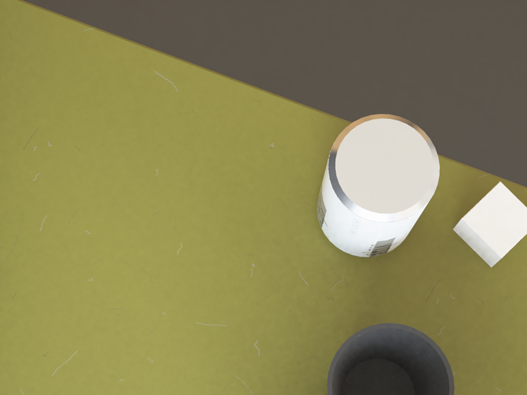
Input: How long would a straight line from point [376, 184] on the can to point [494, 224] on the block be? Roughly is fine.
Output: roughly 12 centimetres
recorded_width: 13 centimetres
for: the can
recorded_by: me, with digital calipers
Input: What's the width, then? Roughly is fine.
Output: 13 centimetres
